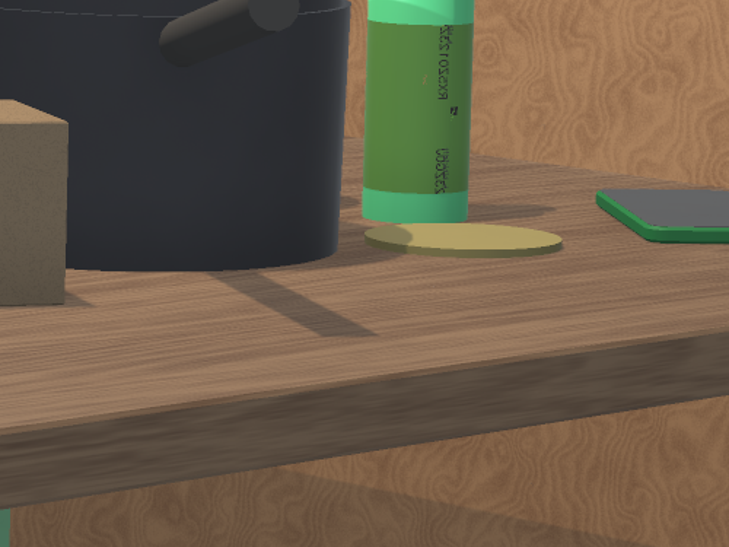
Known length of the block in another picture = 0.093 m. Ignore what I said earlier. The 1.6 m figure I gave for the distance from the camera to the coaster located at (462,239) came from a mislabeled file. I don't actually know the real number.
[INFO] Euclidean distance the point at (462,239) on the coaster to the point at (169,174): 0.2 m.
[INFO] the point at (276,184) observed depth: 2.1 m.
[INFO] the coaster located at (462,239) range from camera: 2.2 m.
